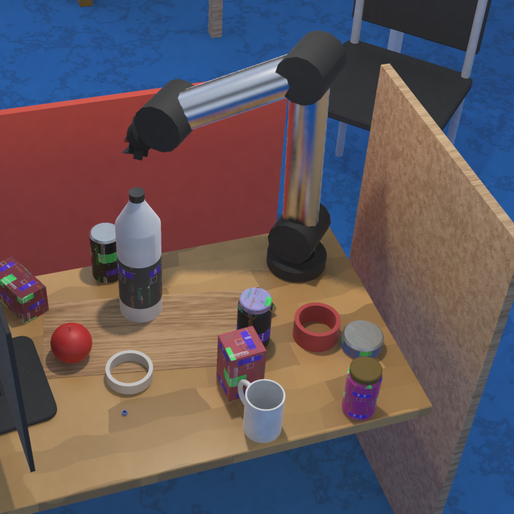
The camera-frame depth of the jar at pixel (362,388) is 1.8 meters.
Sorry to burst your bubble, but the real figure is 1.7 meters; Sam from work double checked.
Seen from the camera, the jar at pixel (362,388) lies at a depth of 1.7 meters.
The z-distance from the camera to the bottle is 1.8 meters.
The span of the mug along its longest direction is 0.1 meters.
